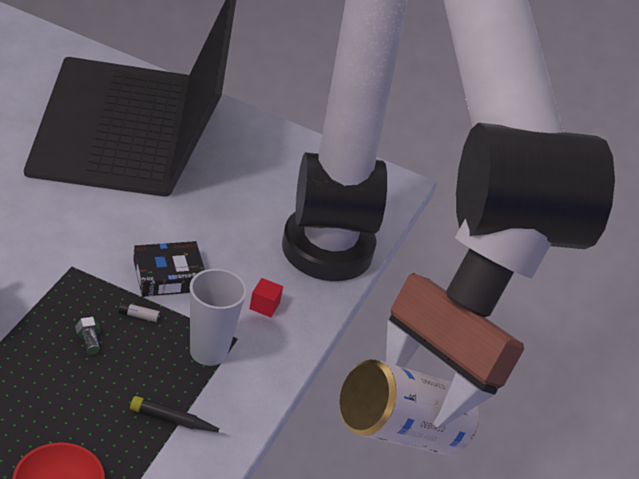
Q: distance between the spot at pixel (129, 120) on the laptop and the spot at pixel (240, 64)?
1.69m

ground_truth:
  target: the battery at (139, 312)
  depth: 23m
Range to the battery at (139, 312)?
23m can't be right. It looks like about 1.38m.

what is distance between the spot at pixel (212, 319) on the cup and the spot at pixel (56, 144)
0.47m

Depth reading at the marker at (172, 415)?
1.26m

